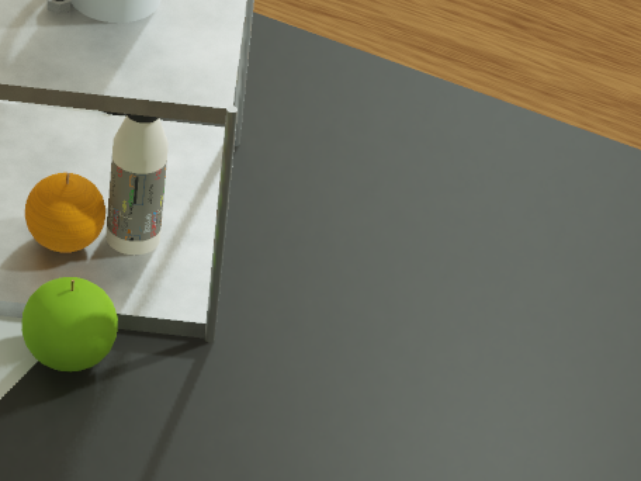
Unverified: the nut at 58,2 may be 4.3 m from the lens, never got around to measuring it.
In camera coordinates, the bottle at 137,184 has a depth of 3.8 m.
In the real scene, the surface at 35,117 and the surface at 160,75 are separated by 0.3 m, point to point.
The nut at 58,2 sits 3.8 m from the camera.
